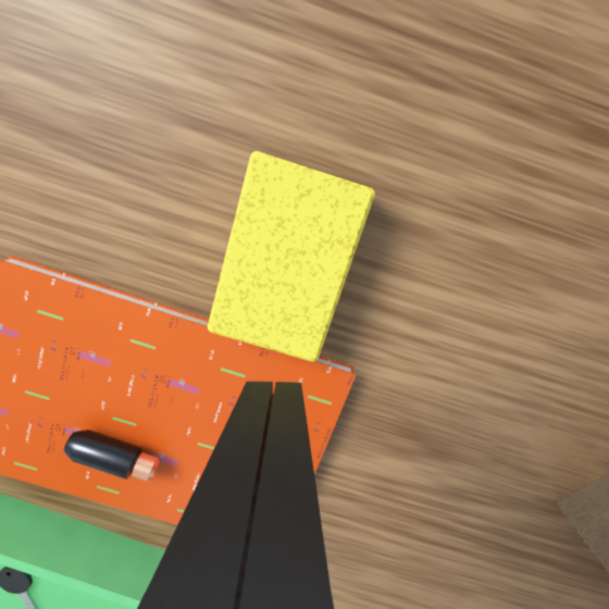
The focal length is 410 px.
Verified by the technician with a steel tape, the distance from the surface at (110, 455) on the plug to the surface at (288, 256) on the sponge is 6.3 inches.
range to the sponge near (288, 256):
7.8 inches
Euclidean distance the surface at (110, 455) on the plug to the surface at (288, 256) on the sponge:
6.3 inches
